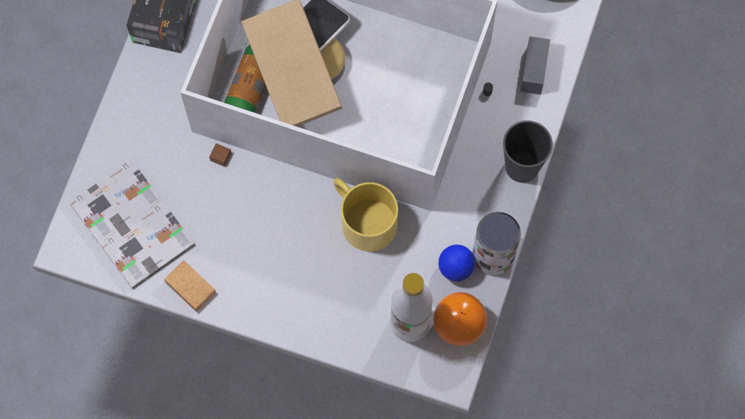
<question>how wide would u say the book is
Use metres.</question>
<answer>Around 0.12 meters across.</answer>
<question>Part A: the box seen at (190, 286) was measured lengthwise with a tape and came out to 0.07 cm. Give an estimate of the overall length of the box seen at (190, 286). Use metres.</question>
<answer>Roughly 0.07 meters. The 0.07 cm figure must have the wrong number or unit.</answer>
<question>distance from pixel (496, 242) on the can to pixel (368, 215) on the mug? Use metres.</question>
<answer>About 0.24 meters, straight-line.</answer>
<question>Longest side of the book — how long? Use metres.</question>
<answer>0.17 meters, roughly.</answer>
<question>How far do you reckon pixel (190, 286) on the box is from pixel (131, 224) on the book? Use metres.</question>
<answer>Somewhere around 0.14 meters.</answer>
